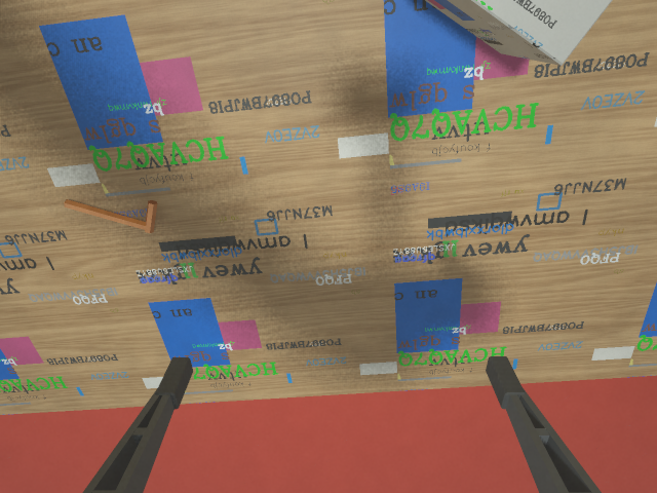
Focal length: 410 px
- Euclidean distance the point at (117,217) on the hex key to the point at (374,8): 22.2 centimeters
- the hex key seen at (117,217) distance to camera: 29.8 centimeters
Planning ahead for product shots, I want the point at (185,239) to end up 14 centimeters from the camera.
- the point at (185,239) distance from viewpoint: 31.2 centimeters
